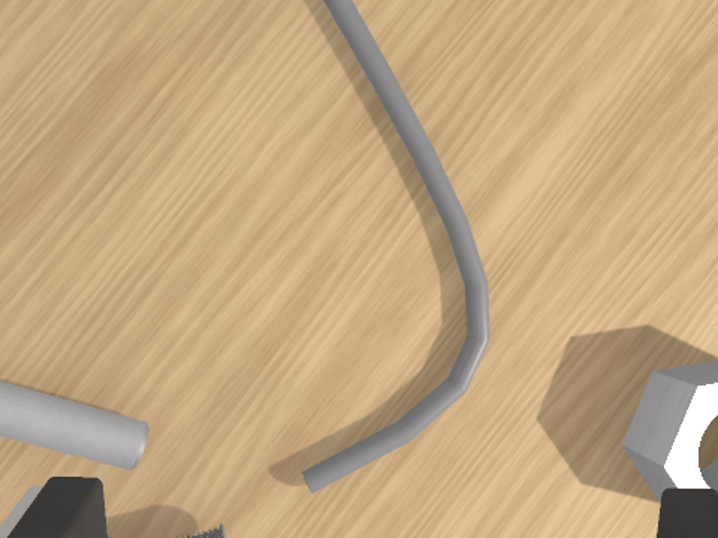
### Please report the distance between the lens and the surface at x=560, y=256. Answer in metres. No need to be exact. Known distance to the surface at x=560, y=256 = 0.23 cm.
Roughly 0.23 m. The 0.23 cm figure must have the wrong number or unit.

